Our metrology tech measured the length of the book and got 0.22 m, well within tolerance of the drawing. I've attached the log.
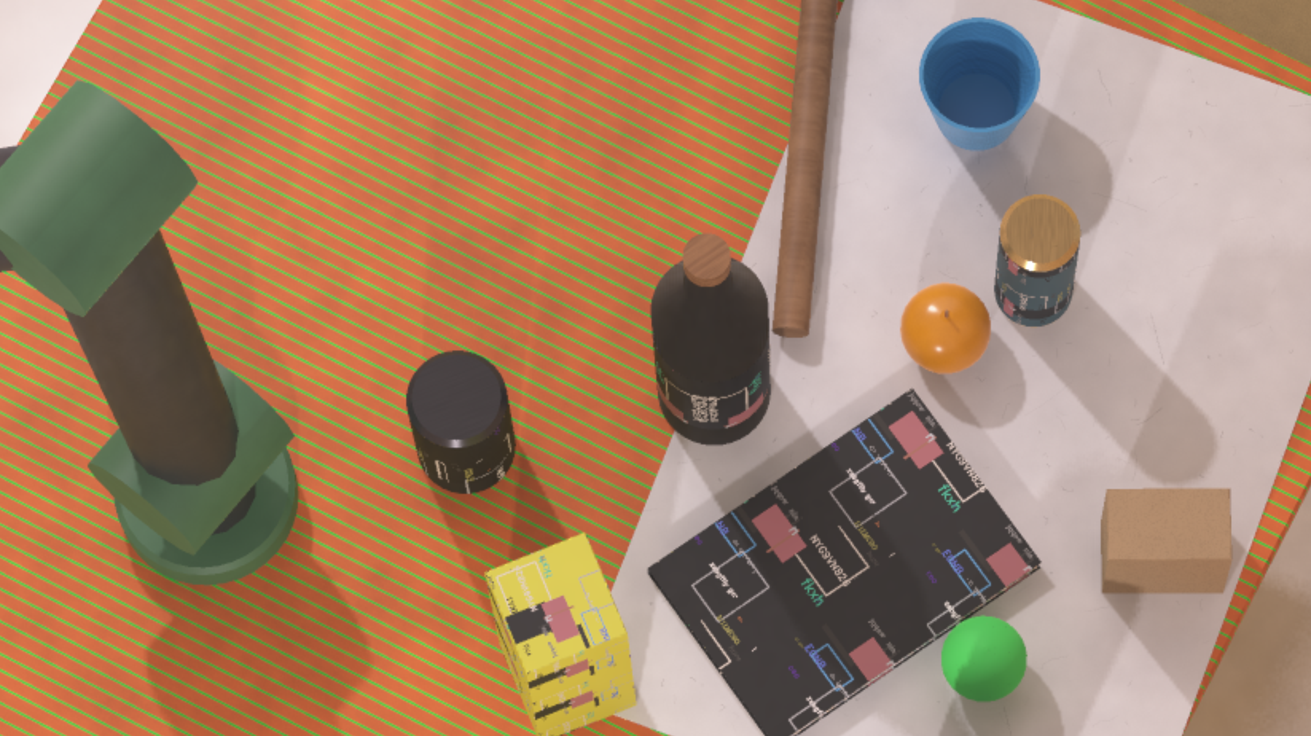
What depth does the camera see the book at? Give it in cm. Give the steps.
Physical size ≈ 22.0 cm (from the question)
Edges: (711, 659), (977, 476)
Apparent size = √((977 - 711)² + (659 - 476)²) = 323 px
Focal length ≈ 5980 px
Distance = focal length · physical size / apparent size = 5980 · 22.0 / 323 = 407.3 cm
